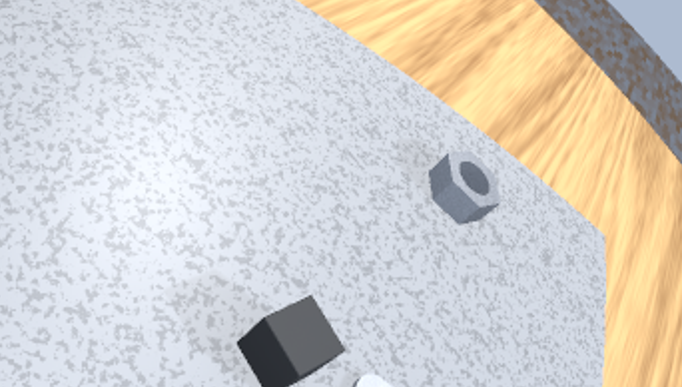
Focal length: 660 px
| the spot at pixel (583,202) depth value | 42.9 centimetres |
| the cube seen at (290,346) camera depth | 21 centimetres |
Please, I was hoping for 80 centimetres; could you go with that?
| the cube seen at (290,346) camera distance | 21 centimetres |
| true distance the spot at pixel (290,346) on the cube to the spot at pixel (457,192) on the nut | 14.5 centimetres |
